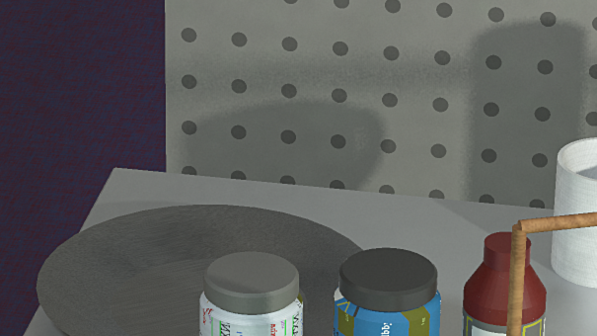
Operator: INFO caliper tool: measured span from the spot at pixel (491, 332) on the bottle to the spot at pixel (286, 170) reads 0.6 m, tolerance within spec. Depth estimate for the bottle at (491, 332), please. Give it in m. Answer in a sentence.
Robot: The range from the camera to the bottle at (491, 332) is 1.86 m.
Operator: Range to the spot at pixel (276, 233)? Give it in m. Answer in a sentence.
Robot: The spot at pixel (276, 233) is at a depth of 2.08 m.
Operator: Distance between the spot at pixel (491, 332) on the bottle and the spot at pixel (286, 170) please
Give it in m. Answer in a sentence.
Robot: The 3D distance between the spot at pixel (491, 332) on the bottle and the spot at pixel (286, 170) comes to 0.6 m.
